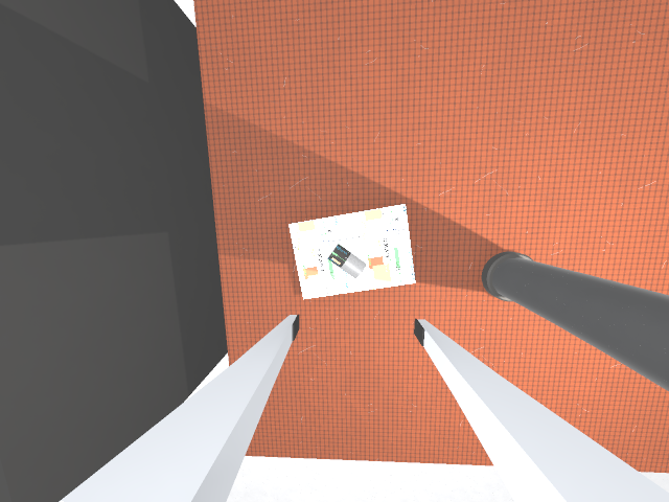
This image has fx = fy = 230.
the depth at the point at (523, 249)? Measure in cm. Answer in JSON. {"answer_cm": 42.8}
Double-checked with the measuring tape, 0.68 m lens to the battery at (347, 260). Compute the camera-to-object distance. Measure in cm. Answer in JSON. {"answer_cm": 68}
